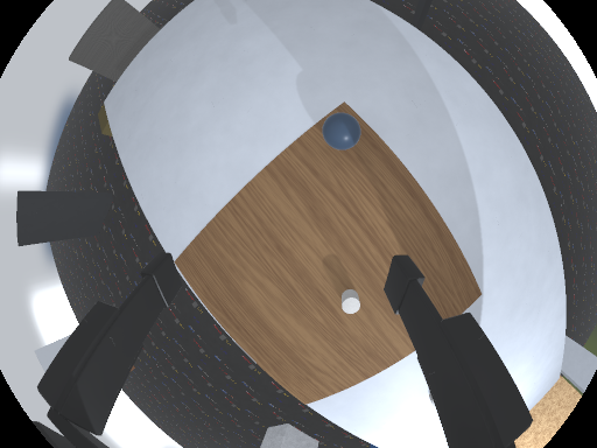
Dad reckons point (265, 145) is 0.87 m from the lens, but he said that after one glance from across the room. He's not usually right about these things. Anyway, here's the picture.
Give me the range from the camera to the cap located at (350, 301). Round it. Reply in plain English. Measured from the camera, the cap located at (350, 301) is 0.22 m away.
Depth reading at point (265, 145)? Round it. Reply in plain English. The distance from the camera to point (265, 145) is 0.25 m.
